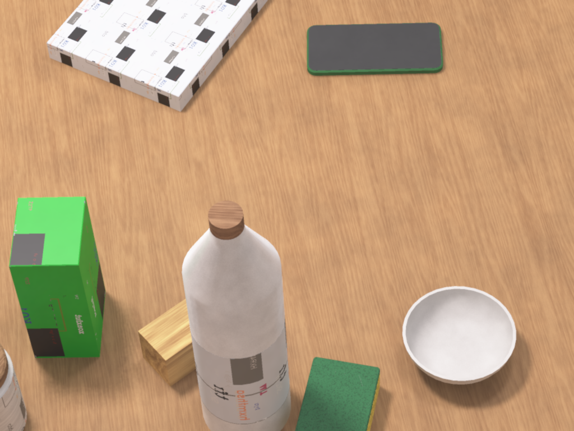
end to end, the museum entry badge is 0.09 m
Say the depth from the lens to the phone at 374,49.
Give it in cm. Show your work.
Actual span ≈ 15.5 cm
Edges: (307, 50), (442, 47)
Span in the image = √((442 - 307)² + (50 - 47)²) = 135 px
Focal length ≈ 1710 px
Depth = focal length × actual span / span in the image = 1710 × 15.5 / 135 = 196.3 cm
